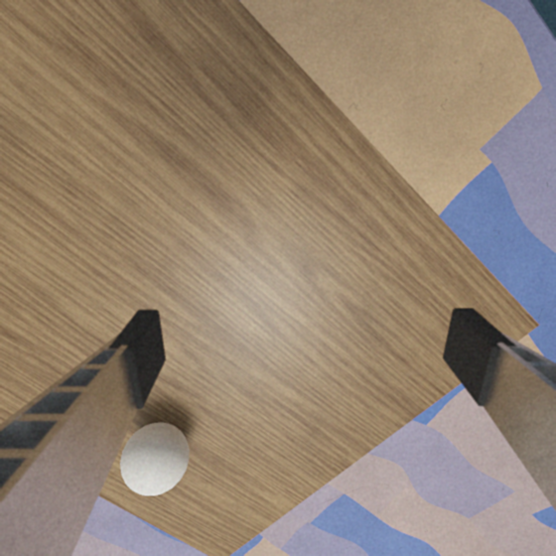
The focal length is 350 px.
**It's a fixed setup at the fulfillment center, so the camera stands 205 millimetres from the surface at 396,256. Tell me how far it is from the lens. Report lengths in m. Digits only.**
0.205

